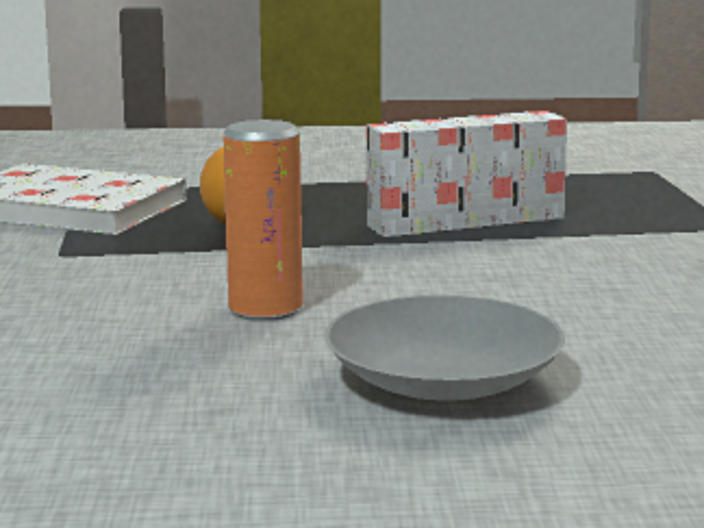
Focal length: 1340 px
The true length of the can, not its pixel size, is 0.139 meters.
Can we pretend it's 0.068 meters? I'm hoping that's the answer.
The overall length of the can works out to 0.139 meters.
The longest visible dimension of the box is 0.176 meters.
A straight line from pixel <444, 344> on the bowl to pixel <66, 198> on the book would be 0.448 meters long.
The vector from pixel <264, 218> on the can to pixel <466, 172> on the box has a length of 0.278 meters.
